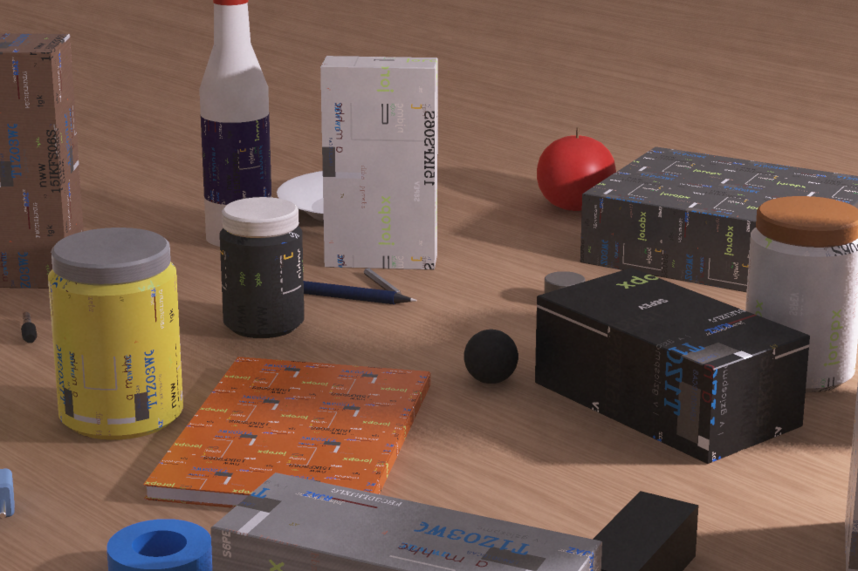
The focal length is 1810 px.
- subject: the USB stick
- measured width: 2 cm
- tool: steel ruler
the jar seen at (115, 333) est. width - 8 cm
